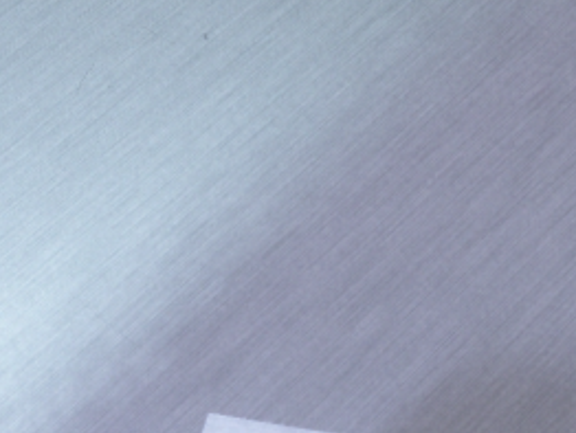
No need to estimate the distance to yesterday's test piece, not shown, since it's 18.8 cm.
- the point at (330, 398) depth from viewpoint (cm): 24.6
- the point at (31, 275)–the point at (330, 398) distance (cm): 11.4
